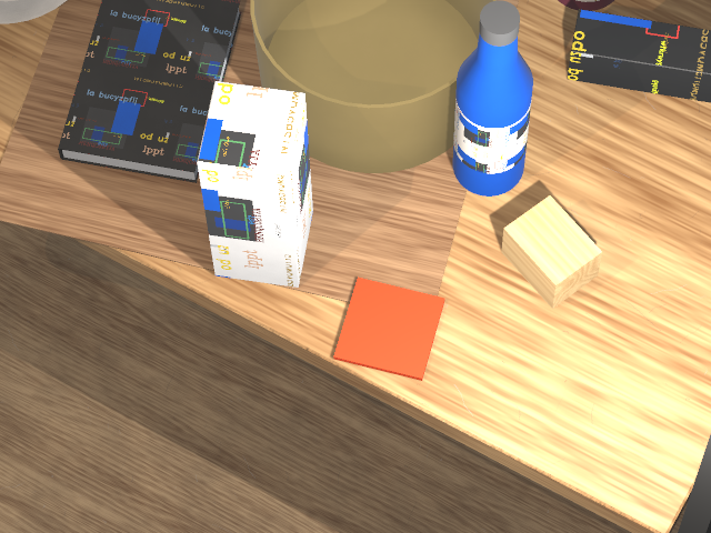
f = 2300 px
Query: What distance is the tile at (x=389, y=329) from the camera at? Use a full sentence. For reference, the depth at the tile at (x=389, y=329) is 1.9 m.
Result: Along the camera's viewing axis, the tile at (x=389, y=329) is 1.9 m out.
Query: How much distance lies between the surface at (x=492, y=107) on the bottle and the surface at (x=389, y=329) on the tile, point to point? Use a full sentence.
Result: The vector from the surface at (x=492, y=107) on the bottle to the surface at (x=389, y=329) on the tile has a length of 0.21 m.
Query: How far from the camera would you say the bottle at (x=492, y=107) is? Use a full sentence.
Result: Along the camera's viewing axis, the bottle at (x=492, y=107) is 1.83 m out.
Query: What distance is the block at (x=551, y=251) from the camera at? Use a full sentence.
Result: The distance from the camera to the block at (x=551, y=251) is 1.89 m.
